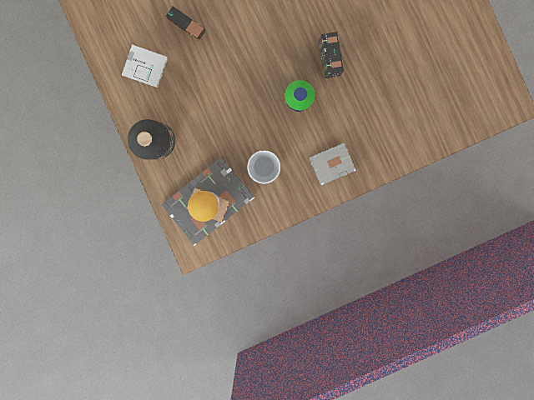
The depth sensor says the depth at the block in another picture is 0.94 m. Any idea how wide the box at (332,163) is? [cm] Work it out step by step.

Depth ≈ 304.6 cm
Endpoints: (314, 171), (350, 156)
Size in pixels = √((350 - 314)² + (171 - 156)²) = 39 px
Focal length ≈ 1310 px
Physical size = depth · size in pixels / focal length = 304.6 · 39 / 1310 = 9.1 cm
